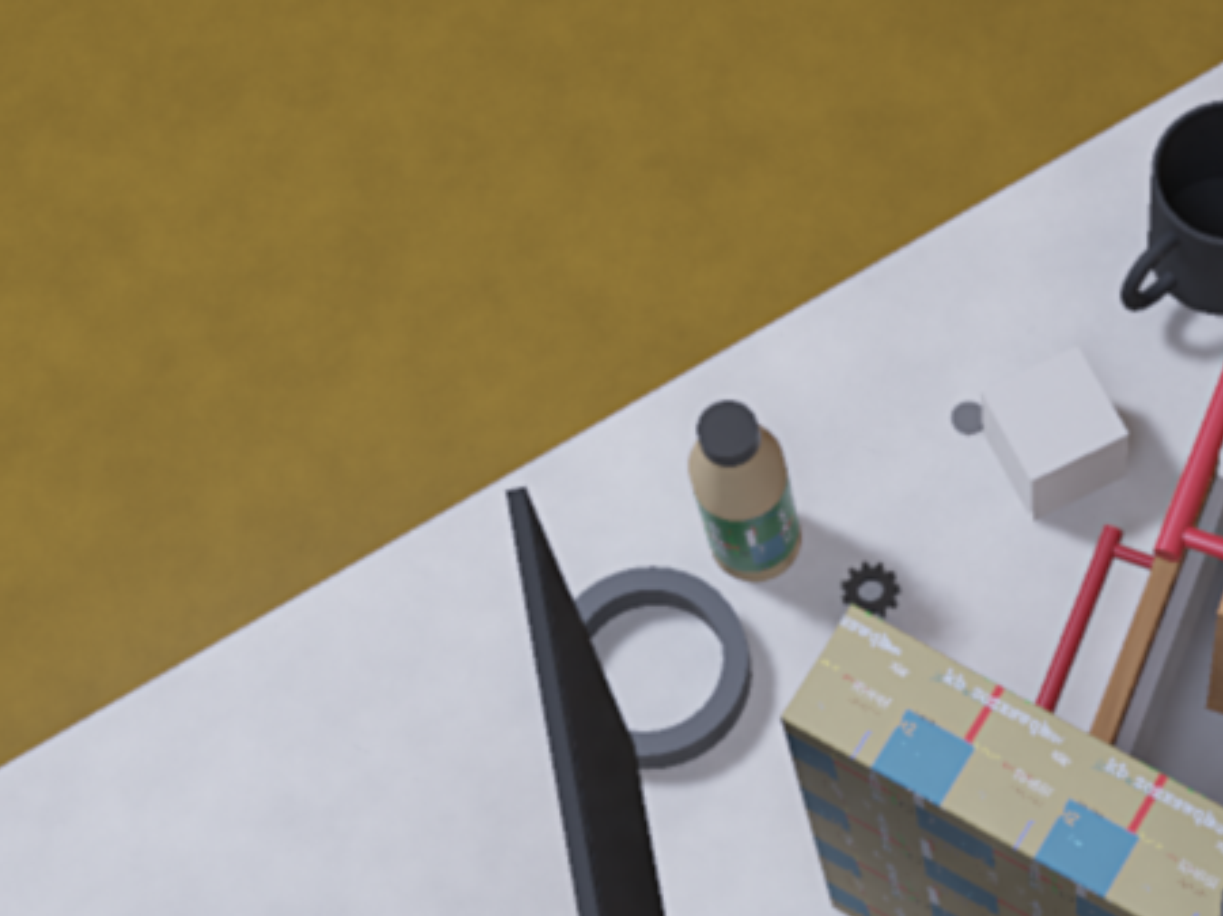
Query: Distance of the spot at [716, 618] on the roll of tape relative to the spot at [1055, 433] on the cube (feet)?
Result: 0.6 feet
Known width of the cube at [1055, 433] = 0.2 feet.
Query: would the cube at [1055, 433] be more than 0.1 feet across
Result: Yes
